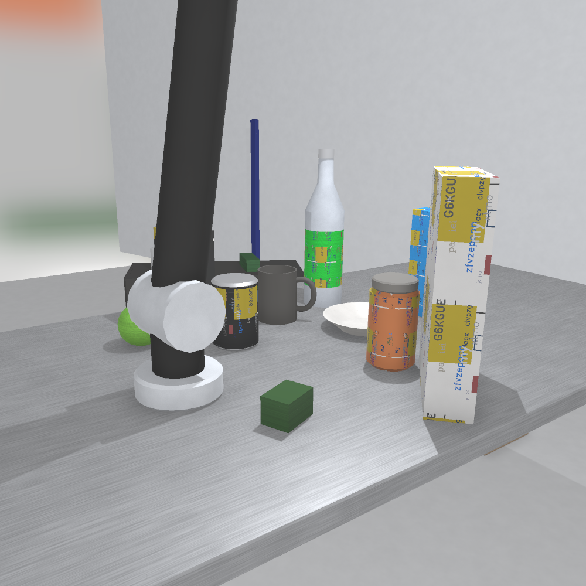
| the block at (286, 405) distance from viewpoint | 0.644 m |
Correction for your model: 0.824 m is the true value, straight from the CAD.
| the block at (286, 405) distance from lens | 0.824 m |
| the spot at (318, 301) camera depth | 1.428 m |
